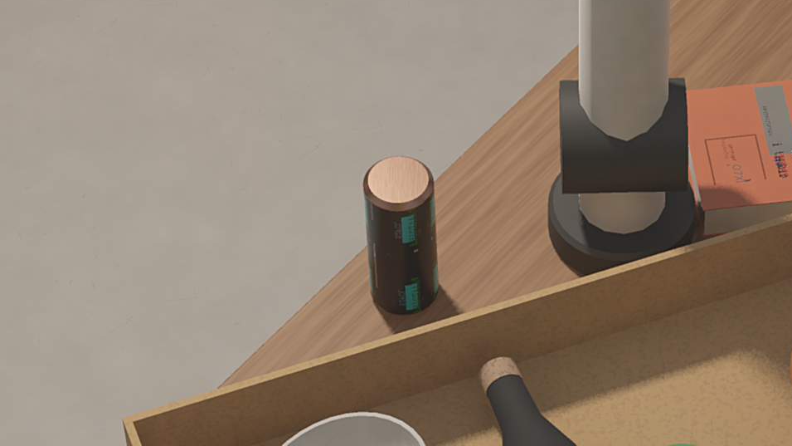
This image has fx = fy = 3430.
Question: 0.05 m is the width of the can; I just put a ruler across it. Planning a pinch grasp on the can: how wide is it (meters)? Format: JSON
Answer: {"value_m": 0.05}

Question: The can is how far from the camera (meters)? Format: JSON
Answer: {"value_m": 2.47}

